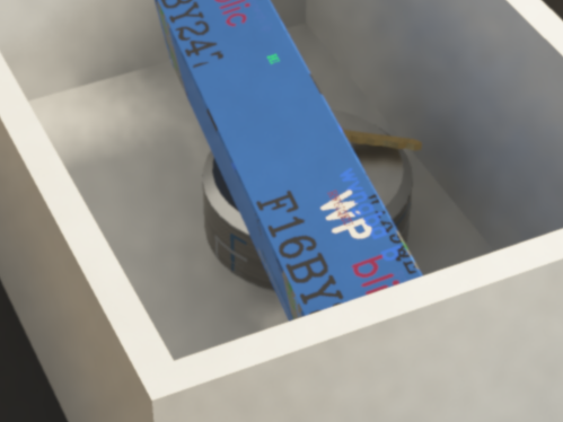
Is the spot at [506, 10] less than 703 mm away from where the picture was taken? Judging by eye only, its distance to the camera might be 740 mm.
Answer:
yes
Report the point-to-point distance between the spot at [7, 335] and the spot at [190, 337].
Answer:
73 mm
